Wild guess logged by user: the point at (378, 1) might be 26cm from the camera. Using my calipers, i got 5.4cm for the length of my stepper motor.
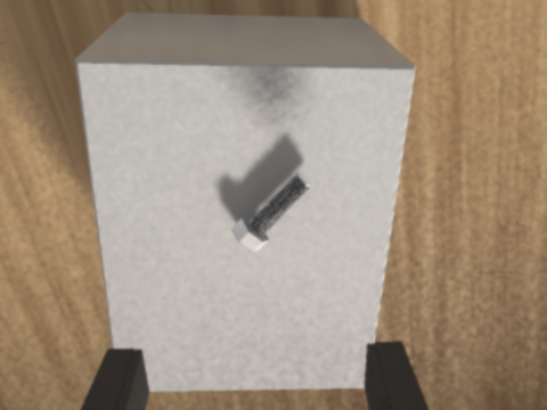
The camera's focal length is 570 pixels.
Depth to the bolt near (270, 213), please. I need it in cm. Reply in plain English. 16cm or so.
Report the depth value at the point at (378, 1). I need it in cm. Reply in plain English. It's 21.4cm away.
